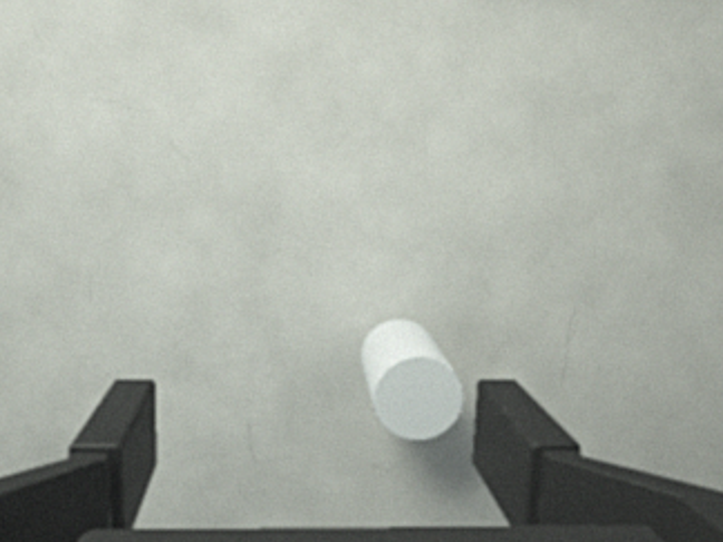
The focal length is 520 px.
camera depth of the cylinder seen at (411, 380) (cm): 26
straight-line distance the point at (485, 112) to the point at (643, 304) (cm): 14
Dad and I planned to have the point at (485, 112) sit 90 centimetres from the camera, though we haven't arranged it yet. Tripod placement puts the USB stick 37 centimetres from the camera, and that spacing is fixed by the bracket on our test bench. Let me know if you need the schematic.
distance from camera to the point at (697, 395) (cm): 34
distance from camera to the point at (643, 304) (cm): 32
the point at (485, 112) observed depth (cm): 28
